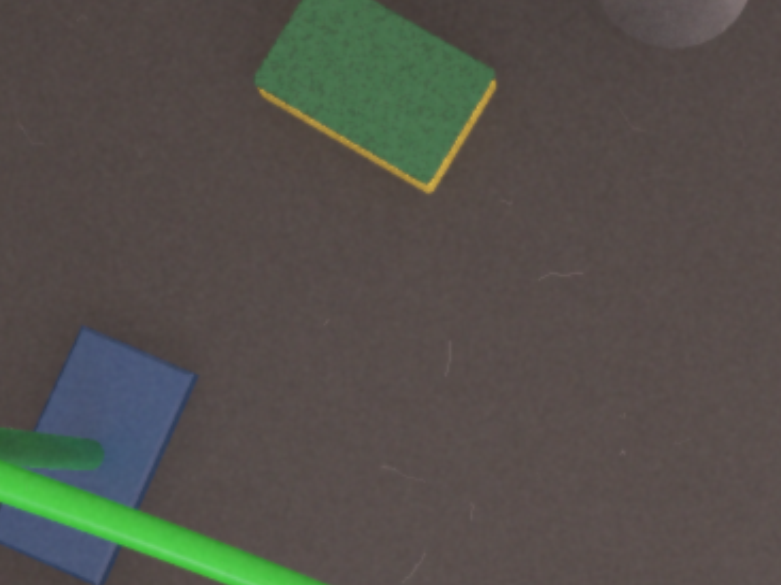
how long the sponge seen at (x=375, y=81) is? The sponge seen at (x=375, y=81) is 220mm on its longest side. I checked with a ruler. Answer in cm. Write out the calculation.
Actual span = 22.0 cm (as stated)
There's nothing to calculate: the length is 22.0 cm.
